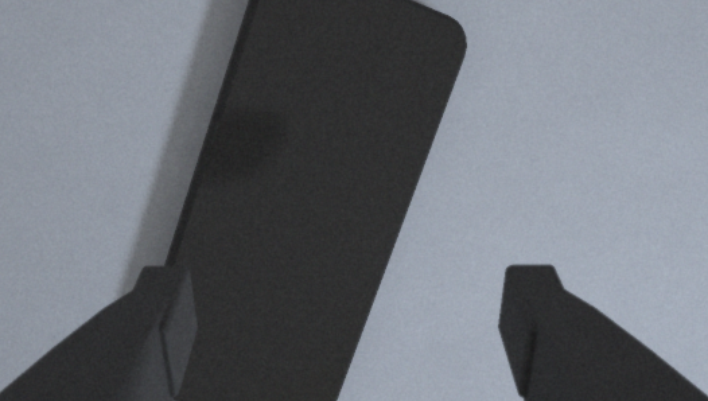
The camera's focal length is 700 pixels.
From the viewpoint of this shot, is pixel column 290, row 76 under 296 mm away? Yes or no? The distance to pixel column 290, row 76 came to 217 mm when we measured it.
yes

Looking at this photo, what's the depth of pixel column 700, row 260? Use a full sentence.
Pixel column 700, row 260 is at a depth of 293 mm.

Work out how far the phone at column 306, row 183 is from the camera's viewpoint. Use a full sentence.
The depth of the phone at column 306, row 183 is 227 mm.

